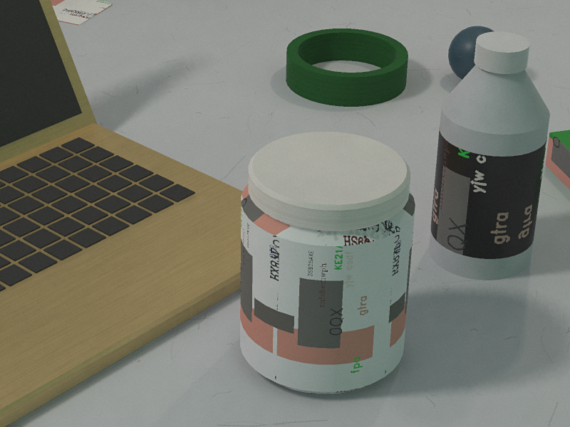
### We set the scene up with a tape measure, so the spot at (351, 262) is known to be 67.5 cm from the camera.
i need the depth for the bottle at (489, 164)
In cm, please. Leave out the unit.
78.1

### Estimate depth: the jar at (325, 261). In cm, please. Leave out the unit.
67.3

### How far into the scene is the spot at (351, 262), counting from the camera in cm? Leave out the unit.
67.5

